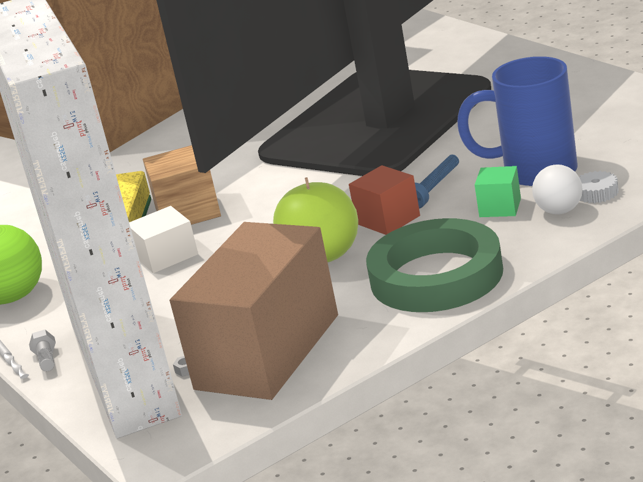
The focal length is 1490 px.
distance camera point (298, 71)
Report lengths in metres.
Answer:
1.388 m
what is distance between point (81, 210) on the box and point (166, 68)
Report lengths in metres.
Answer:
0.618 m
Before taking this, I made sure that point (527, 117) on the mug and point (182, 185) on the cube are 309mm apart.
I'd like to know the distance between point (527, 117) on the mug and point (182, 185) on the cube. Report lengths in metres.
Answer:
0.309 m
